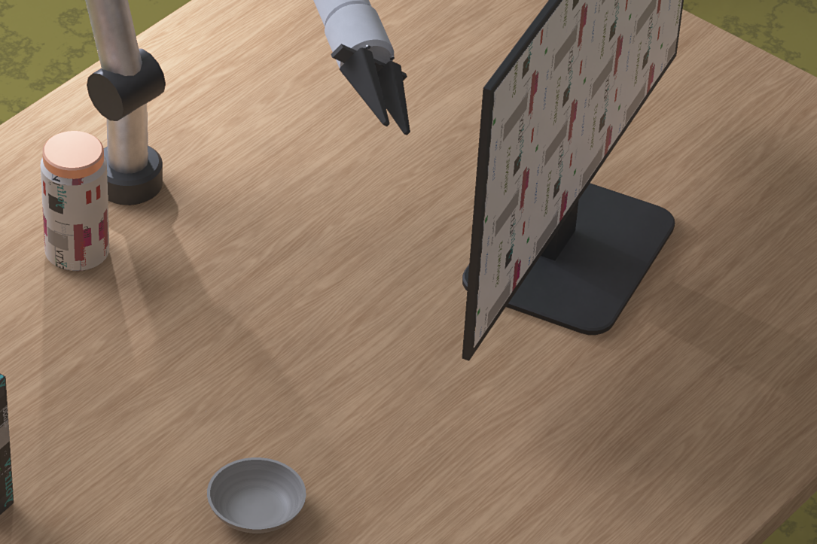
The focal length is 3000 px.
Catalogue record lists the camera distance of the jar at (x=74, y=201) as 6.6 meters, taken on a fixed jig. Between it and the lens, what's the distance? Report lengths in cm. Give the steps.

Depth ≈ 660.0 cm, as given
So the depth is 660.0 cm.
